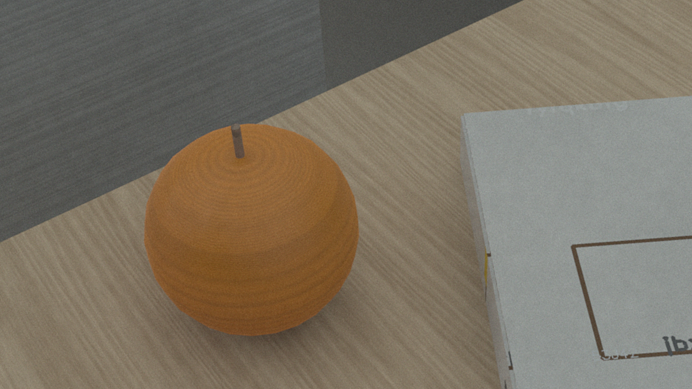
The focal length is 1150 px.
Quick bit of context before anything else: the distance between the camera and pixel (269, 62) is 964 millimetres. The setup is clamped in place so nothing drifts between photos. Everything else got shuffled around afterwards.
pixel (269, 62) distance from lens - 964 millimetres
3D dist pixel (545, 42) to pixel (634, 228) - 149 millimetres
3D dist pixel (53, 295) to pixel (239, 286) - 98 millimetres
